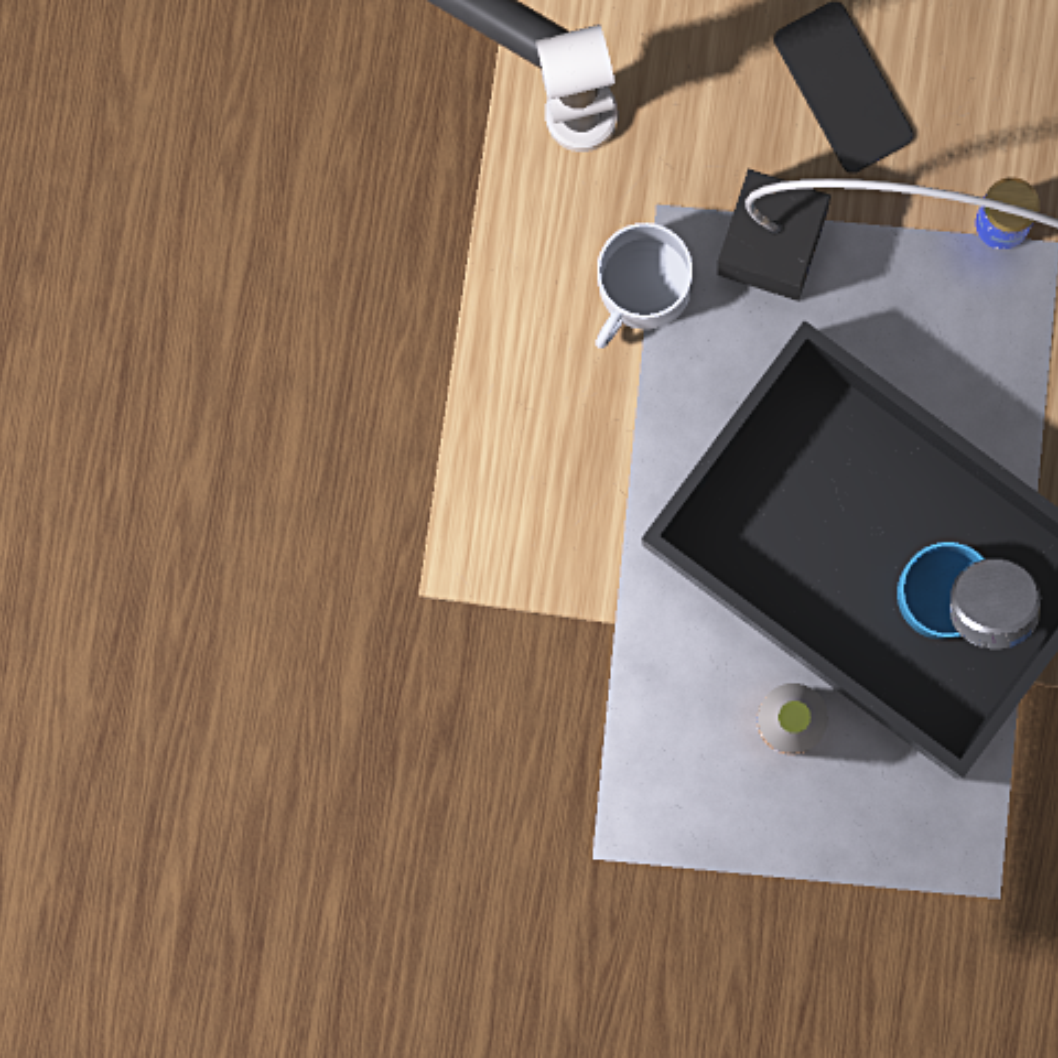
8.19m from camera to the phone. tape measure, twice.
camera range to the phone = 8.19m
